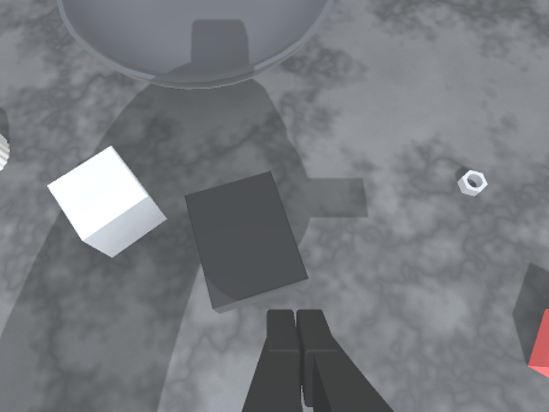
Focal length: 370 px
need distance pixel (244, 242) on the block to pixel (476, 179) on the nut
Roughly 14.7 centimeters

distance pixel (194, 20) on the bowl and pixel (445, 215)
Roughly 22 centimeters

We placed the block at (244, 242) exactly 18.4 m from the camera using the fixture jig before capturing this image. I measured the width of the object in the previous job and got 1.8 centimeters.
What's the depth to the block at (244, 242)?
Roughly 18.4 centimeters. The 18.4 m figure must have the wrong number or unit.

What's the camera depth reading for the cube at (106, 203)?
Roughly 18 centimeters

